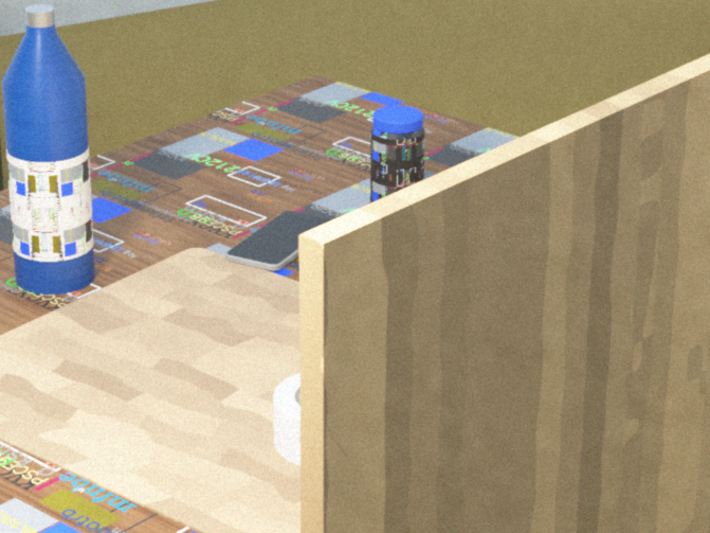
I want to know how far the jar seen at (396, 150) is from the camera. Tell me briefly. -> The jar seen at (396, 150) sits about 8.1 feet away.
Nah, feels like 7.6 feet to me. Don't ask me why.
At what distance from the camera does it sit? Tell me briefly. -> Approximately 8.1 feet.
